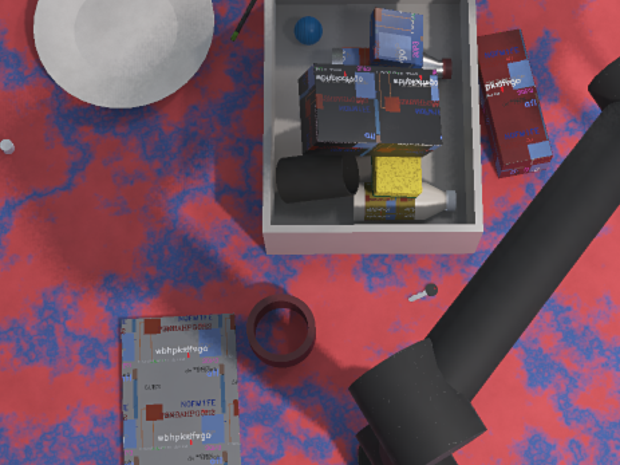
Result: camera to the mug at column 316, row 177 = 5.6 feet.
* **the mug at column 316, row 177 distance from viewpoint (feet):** 5.6
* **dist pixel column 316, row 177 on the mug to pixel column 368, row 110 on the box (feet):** 0.4
